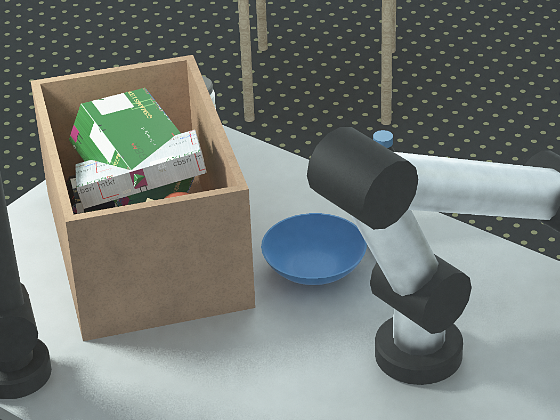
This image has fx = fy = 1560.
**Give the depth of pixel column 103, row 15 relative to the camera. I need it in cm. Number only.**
483

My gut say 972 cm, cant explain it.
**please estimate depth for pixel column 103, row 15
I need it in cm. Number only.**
483

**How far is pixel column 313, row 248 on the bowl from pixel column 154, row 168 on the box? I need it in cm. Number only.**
31

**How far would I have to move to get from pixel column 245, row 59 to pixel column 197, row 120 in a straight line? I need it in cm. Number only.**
175

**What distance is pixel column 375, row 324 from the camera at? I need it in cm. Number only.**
229

